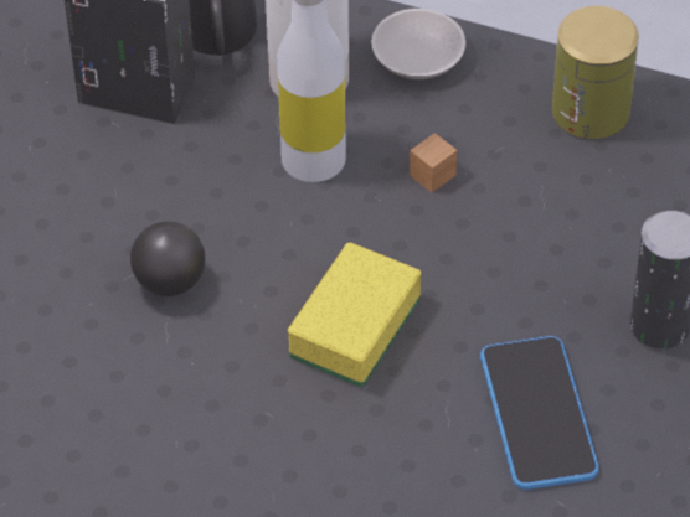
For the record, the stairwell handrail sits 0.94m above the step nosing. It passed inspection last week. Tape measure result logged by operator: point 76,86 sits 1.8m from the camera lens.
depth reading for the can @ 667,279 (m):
1.61
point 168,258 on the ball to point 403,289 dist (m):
0.16
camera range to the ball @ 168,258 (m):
1.66
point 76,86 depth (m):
1.8
